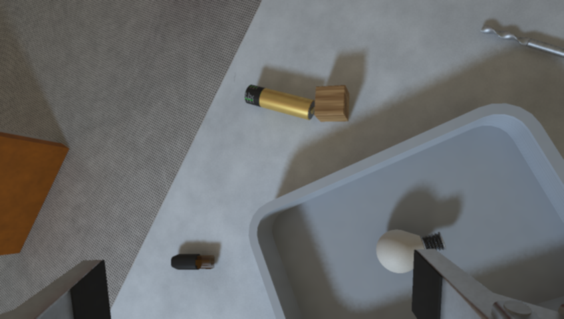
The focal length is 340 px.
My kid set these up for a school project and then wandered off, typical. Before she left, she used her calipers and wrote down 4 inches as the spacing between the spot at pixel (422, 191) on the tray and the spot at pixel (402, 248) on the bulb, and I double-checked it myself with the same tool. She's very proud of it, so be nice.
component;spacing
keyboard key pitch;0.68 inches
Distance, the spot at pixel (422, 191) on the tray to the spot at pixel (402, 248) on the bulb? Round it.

4 inches

